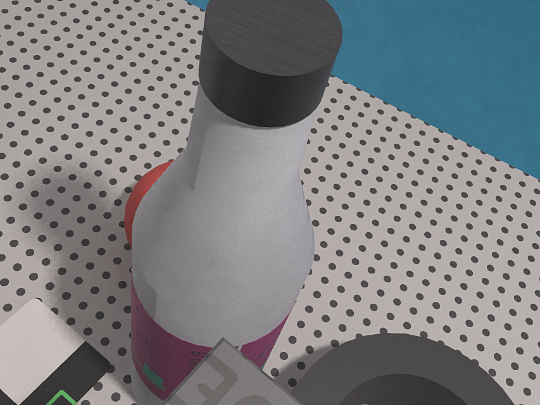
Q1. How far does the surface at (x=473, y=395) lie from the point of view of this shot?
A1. 309 mm

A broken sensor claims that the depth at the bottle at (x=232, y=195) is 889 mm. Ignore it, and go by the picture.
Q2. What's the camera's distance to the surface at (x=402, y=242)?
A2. 403 mm

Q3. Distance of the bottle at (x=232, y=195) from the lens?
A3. 179 mm

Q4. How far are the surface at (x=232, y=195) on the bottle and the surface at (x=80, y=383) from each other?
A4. 191 mm

